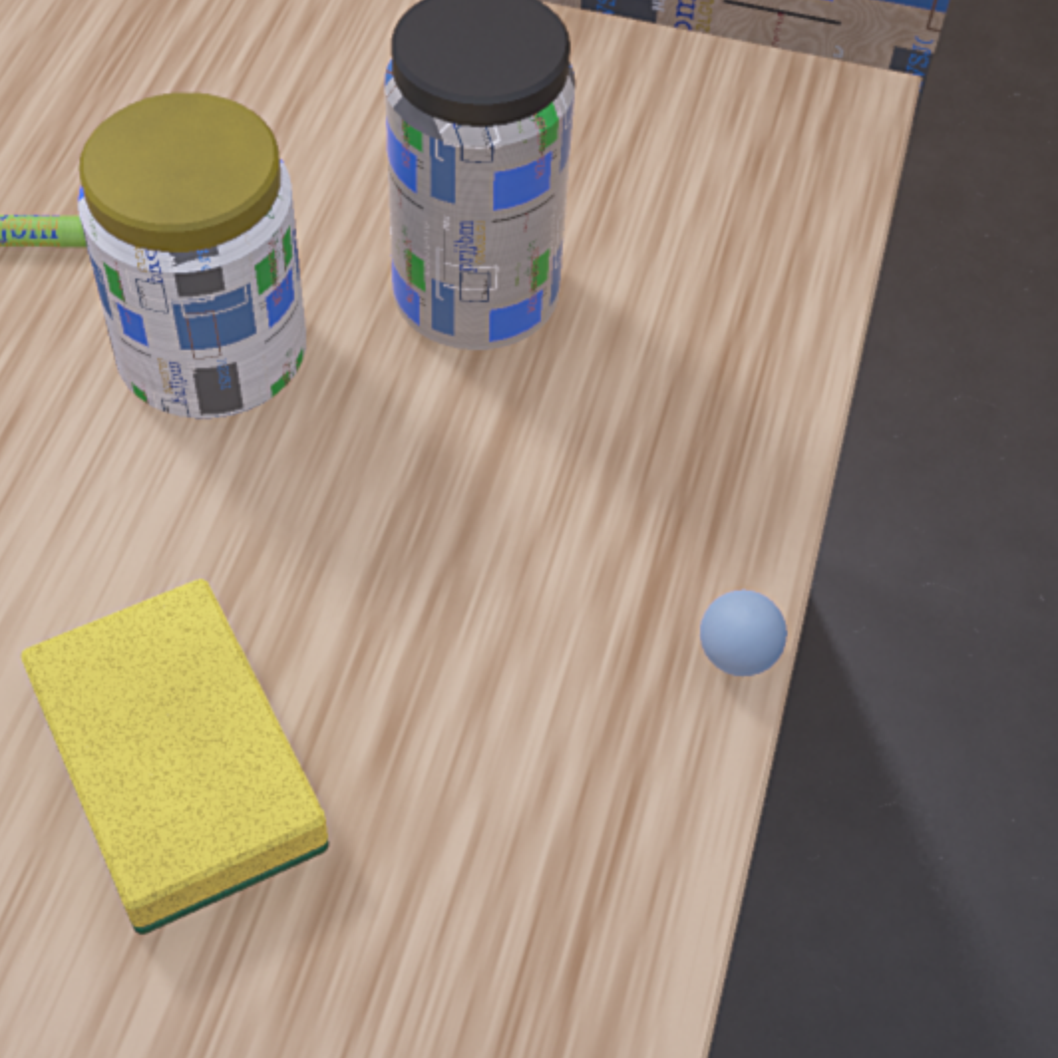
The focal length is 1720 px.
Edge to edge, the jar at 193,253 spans 8 cm.
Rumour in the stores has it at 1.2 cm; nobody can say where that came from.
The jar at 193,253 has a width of 8 cm.
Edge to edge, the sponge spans 7.3 cm.
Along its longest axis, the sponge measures 11.6 cm.
